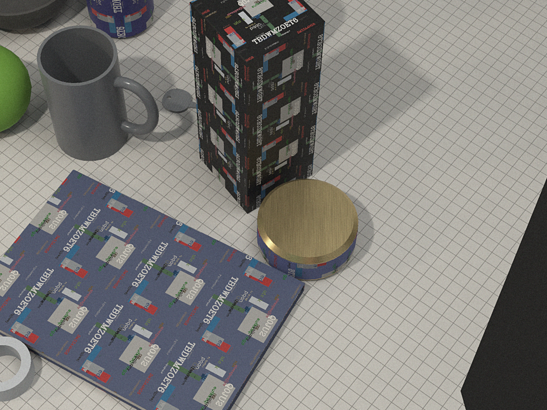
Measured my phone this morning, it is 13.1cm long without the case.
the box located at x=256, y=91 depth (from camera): 80.6cm
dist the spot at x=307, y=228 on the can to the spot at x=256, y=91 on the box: 14cm
